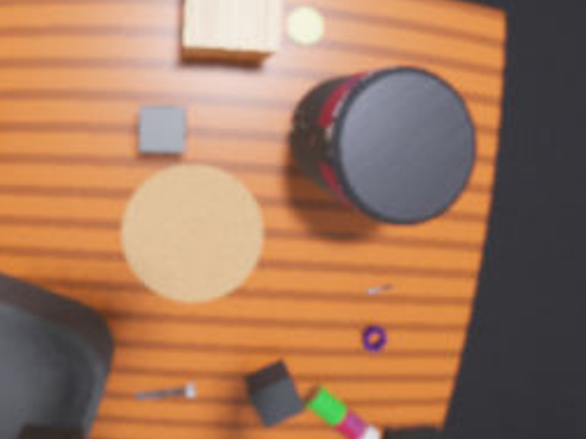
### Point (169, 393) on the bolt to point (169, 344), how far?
1.4 in

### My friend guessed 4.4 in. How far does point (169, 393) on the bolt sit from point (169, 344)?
1.4 in

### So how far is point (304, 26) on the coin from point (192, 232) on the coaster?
5.8 in

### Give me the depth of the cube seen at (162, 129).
11.9 in

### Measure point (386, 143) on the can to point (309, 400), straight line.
8.1 in

